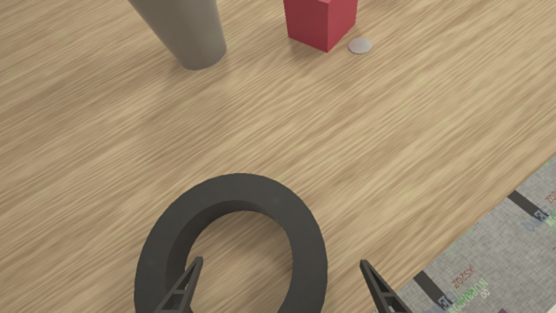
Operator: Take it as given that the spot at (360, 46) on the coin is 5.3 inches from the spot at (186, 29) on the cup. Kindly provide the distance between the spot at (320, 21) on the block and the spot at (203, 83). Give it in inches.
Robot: 4.1 inches
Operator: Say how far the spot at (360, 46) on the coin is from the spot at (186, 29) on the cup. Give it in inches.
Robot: 5.3 inches
